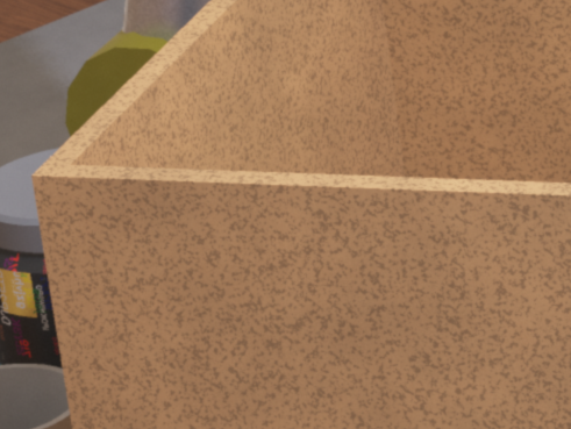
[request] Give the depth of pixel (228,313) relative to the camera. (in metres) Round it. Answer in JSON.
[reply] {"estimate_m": 1.6}
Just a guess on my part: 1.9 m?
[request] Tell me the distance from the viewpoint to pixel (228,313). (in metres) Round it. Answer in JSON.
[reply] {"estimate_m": 1.6}
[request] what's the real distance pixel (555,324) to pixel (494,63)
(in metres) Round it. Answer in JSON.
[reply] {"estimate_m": 0.3}
